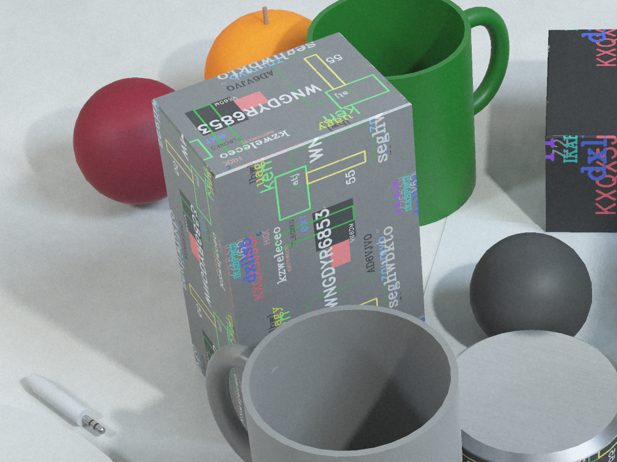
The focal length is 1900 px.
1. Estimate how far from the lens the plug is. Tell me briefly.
89.4 cm or so.
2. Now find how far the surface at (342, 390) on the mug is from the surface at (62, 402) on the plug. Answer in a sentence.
It's about 15.4 cm.
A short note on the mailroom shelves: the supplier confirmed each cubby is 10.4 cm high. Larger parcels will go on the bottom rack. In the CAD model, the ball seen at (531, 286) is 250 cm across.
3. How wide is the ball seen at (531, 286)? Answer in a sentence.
That 250 cm doesn't fit this picture. I'd estimate 5.5 cm.
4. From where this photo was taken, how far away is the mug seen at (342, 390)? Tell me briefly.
Close to 80.8 cm.
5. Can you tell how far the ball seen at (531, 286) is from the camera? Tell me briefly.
Around 85.9 cm.
